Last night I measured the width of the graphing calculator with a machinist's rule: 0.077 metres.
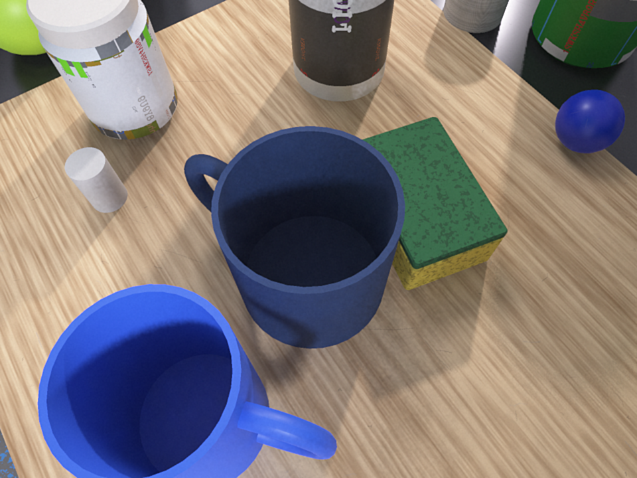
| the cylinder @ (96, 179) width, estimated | 0.02 metres. |
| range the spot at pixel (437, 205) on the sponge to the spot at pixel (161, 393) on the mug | 0.18 metres. |
